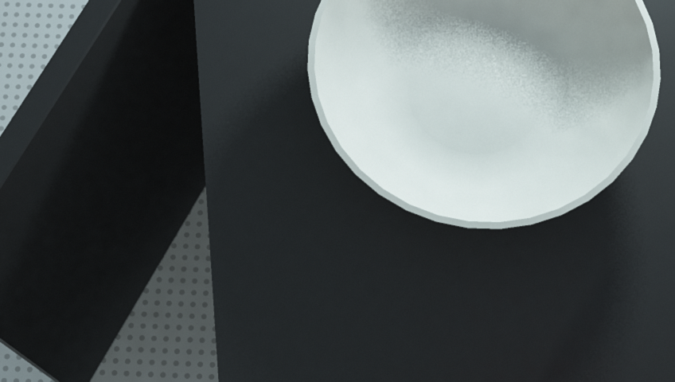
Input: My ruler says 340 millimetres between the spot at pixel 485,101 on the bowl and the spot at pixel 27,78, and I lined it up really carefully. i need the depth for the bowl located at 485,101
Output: 417 millimetres.
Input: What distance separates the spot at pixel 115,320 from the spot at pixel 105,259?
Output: 69 millimetres.
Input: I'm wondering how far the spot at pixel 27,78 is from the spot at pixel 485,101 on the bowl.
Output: 340 millimetres.
